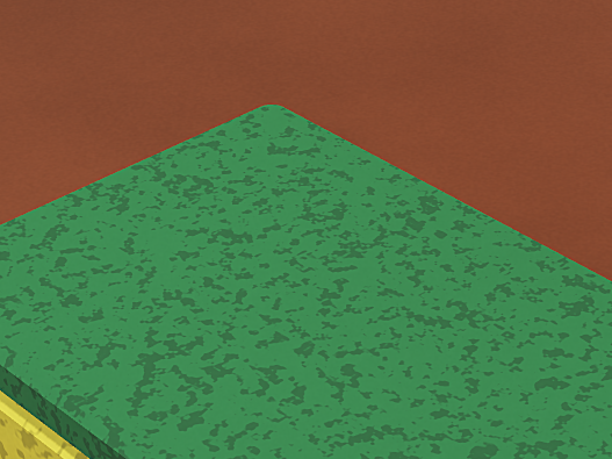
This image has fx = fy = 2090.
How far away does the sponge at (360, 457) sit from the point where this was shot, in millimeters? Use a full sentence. The z-distance from the camera to the sponge at (360, 457) is 214 mm.
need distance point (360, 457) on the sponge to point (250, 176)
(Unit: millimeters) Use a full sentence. Taking depth into account, point (360, 457) on the sponge and point (250, 176) are 58 mm apart.
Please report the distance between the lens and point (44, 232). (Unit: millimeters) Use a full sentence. Seen from the camera, point (44, 232) lies at a depth of 252 mm.
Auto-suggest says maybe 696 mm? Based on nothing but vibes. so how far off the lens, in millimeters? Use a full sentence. The camera sees point (44, 232) at a depth of 252 mm.
